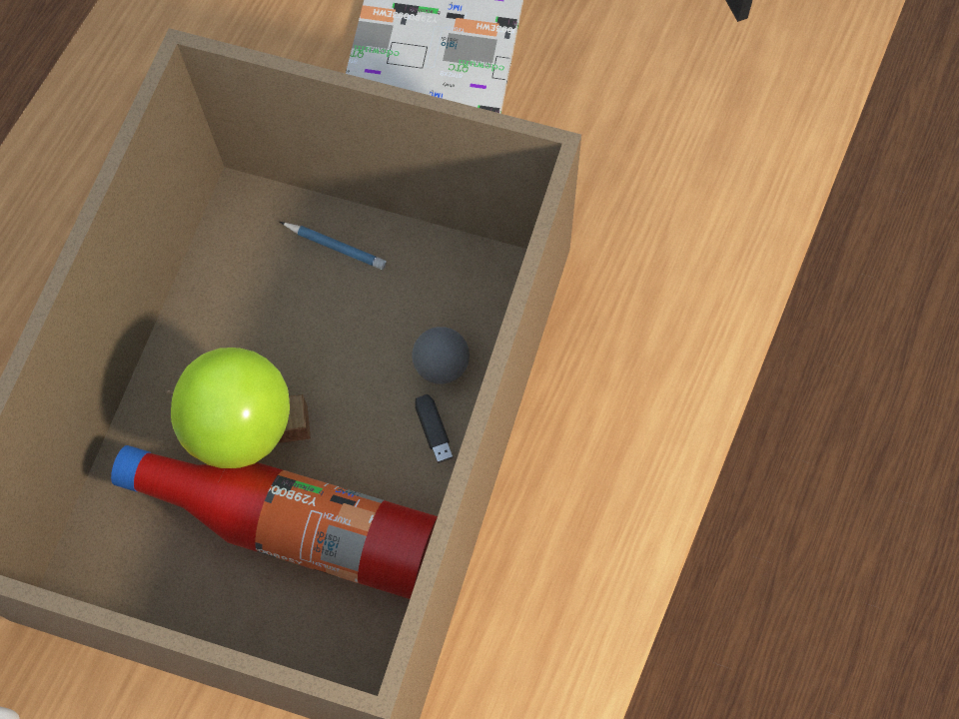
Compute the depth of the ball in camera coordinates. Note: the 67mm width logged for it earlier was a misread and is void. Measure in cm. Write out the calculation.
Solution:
Real span ≈ 4.1 cm
Edges: (420, 335), (460, 375)
Apparent span = √((460 − 420)² + (375 − 335)²) = 57 px
Focal length ≈ 1310 px
Distance from the camera = focal length × real span / apparent span = 1310 × 4.1 / 57 = 94.2 cm
